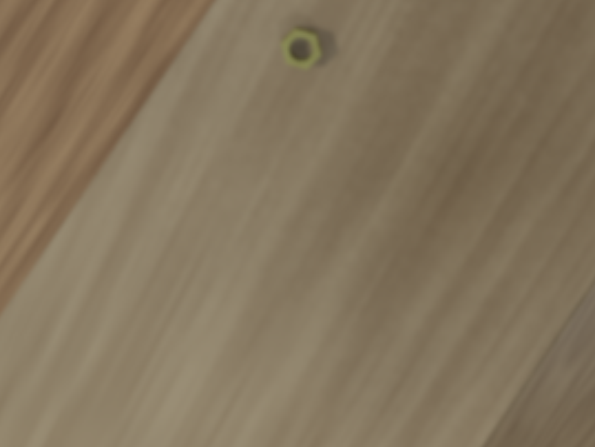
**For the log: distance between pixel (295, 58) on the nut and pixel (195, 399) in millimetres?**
111 mm

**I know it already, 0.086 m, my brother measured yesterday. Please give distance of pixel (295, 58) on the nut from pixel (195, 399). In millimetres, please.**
86 mm

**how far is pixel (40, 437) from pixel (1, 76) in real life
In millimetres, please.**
87 mm

